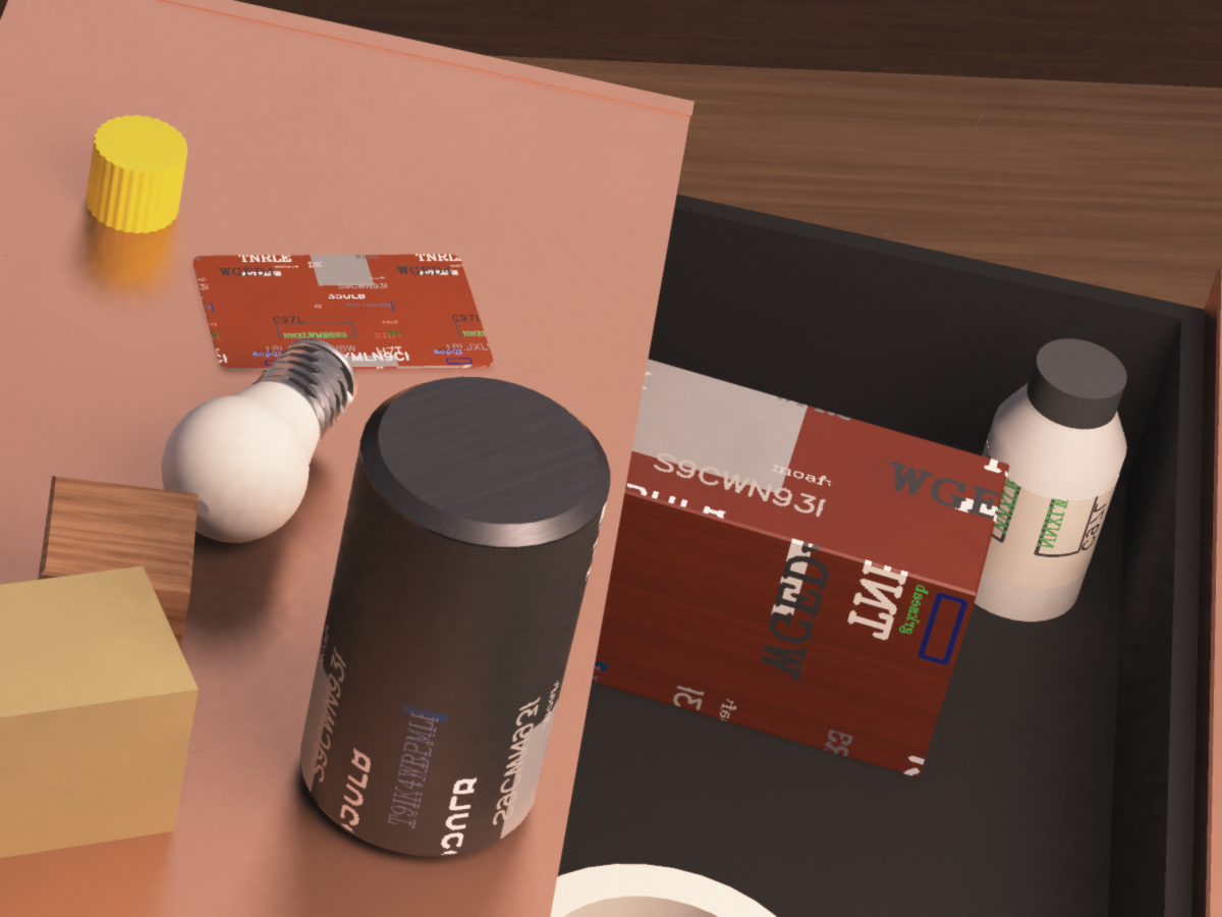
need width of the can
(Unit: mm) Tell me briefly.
Maybe 65 mm.

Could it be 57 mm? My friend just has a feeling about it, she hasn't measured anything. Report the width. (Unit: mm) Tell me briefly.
I'd say 65 mm.

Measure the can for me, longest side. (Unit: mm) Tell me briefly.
About 133 mm, I think.

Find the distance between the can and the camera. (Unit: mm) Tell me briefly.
1179 mm or so.

